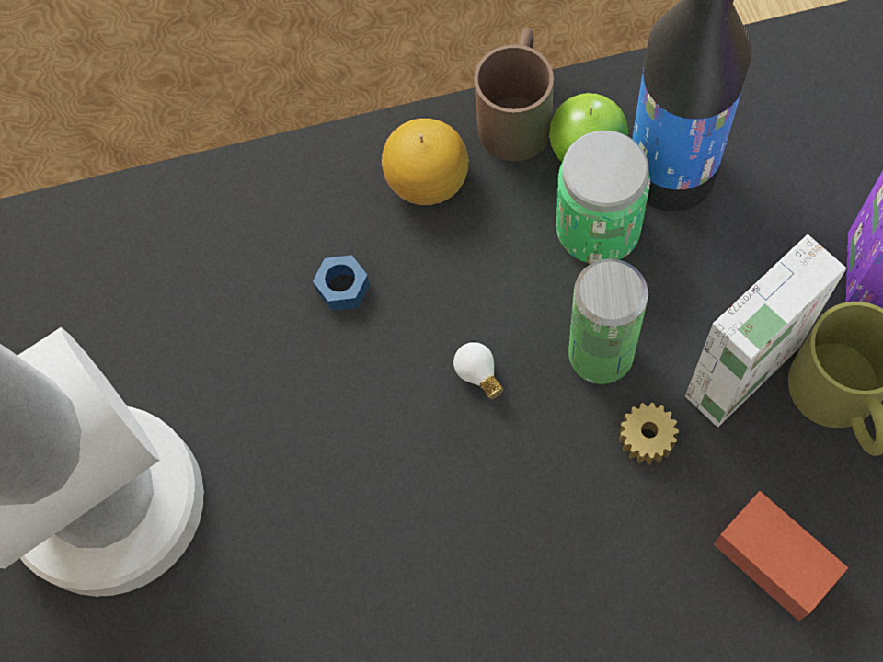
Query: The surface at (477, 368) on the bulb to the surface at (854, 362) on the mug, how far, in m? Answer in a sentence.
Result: From the surface at (477, 368) on the bulb to the surface at (854, 362) on the mug it is 0.307 m.
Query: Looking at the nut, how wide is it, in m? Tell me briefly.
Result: Measured across, the nut comes to 0.04 m.
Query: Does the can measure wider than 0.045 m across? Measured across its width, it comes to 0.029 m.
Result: No
